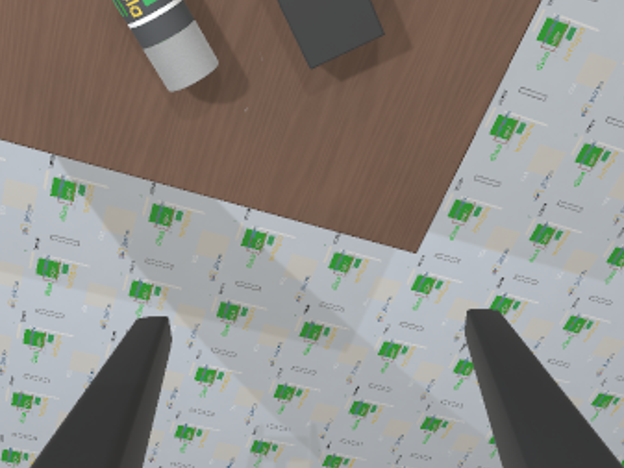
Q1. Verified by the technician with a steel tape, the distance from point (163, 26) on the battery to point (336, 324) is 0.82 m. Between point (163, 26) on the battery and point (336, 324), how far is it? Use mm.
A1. 820 mm

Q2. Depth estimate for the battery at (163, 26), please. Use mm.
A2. Depth: 288 mm.

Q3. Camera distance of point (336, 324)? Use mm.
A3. It's 1066 mm away.

